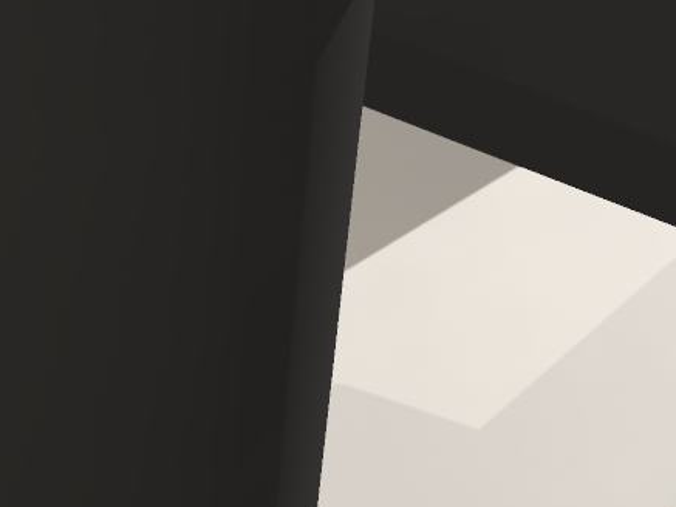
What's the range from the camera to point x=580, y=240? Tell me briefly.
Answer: Roughly 92 cm from the viewpoint.
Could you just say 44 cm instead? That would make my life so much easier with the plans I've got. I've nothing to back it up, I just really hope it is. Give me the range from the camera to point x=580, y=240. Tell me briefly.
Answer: The camera is 92 cm from point x=580, y=240.
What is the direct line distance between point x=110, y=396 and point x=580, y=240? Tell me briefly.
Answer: Approximately 48 cm.
